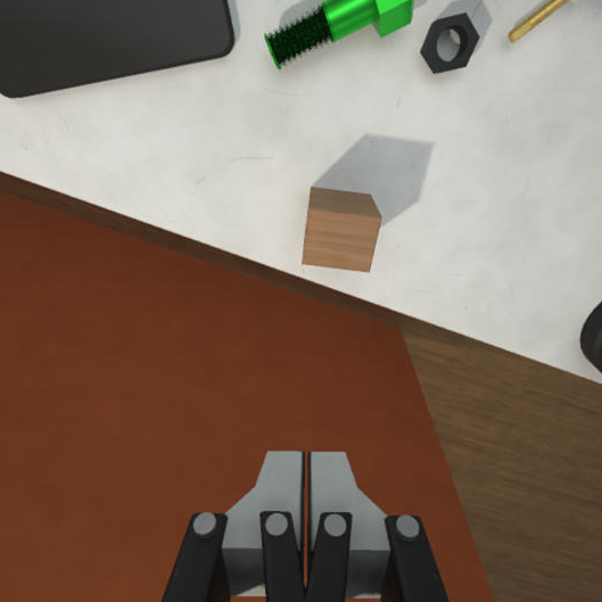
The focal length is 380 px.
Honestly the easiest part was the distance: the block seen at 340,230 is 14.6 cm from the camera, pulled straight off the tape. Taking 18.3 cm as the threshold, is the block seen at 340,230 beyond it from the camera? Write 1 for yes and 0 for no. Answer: 0
